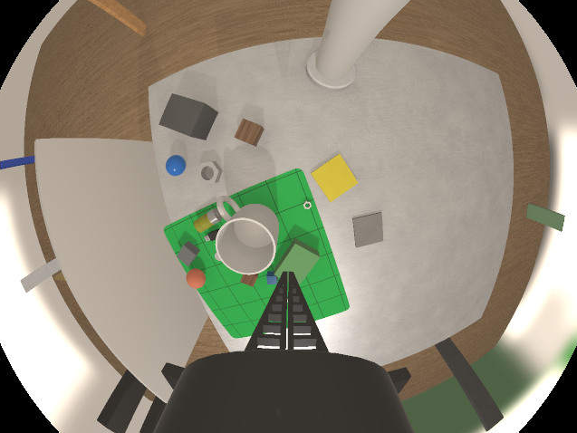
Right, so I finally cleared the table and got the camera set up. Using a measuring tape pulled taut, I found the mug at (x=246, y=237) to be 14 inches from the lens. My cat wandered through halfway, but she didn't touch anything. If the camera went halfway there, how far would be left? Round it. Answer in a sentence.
It works out to 7 inches.

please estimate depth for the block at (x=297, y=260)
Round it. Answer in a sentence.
The camera is 13 inches from the block at (x=297, y=260).

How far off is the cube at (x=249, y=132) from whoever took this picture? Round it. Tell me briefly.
11 inches from the camera.

